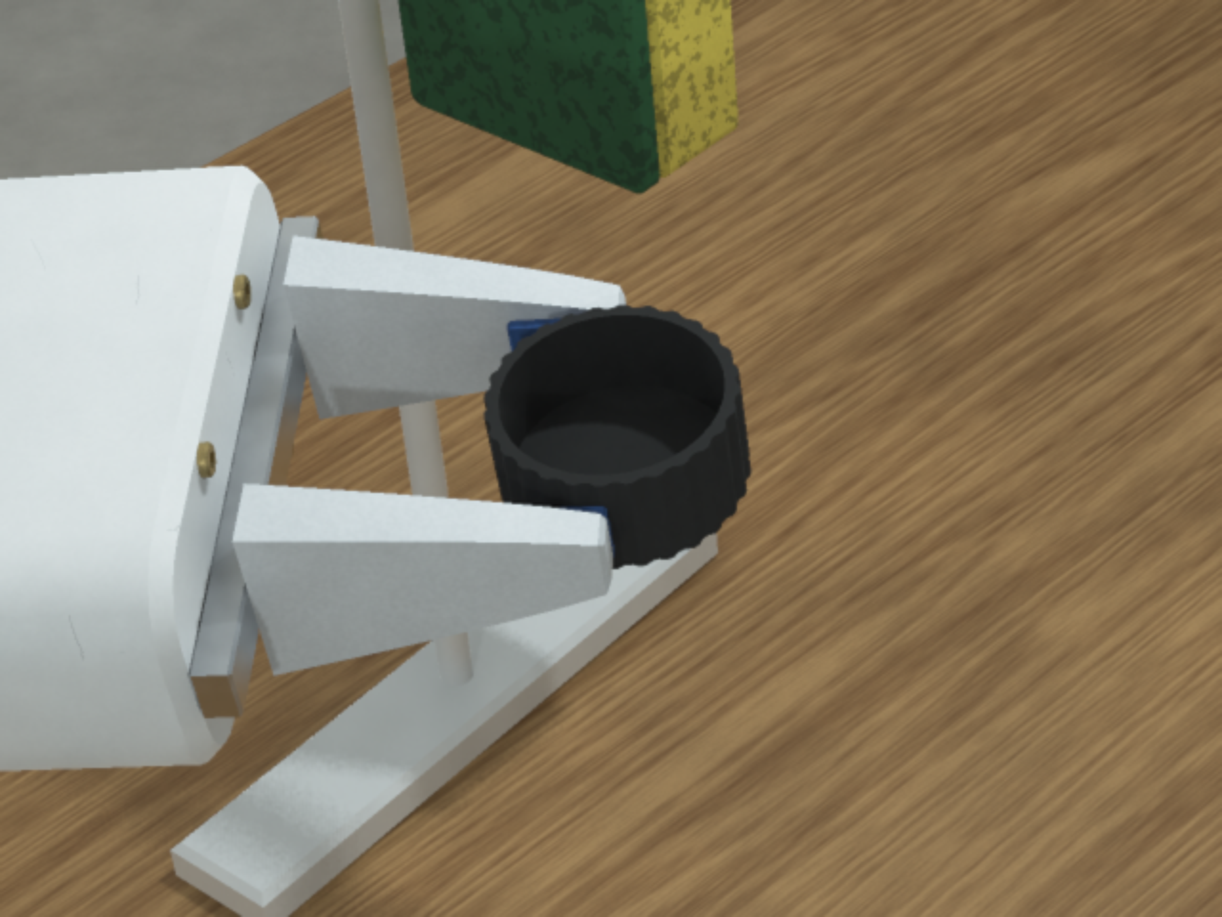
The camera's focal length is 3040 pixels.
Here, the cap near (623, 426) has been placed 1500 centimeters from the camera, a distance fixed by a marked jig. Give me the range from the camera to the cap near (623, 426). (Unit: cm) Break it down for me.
1500 centimeters can't be right, so I'll go by the picture.
Physical size ≈ 3.6 cm
Opposite edges: (492, 453), (746, 420)
Size in the image = √((746 − 492)² + (453 − 420)²) = 256 px
Depth = focal length × physical size / size in the image = 3040 × 3.6 / 256 = 42.8 cm
